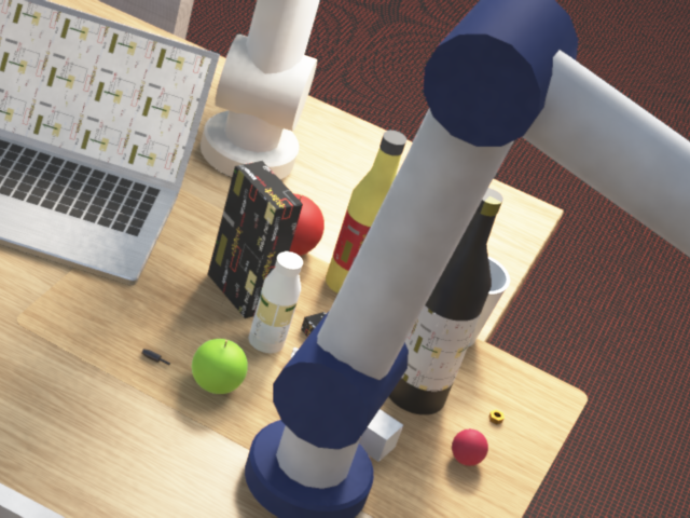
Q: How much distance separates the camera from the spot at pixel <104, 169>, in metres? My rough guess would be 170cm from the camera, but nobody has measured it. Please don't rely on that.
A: Depth: 2.11m.
